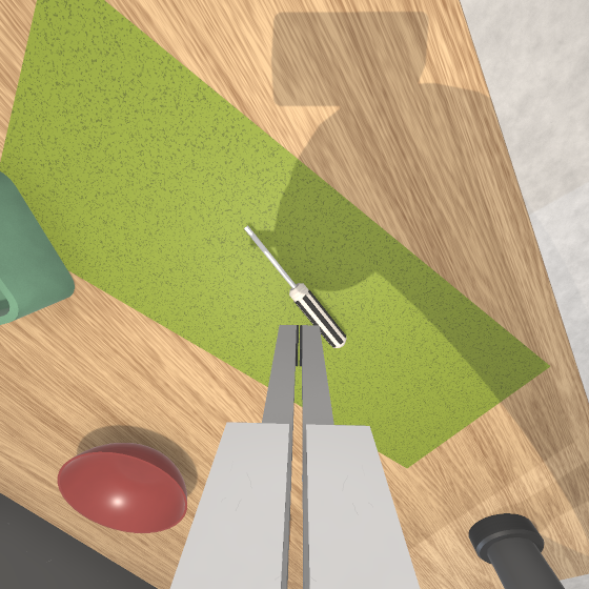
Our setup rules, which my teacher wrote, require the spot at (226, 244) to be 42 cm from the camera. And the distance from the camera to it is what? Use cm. 22 cm
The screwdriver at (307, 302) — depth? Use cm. 21.9 cm
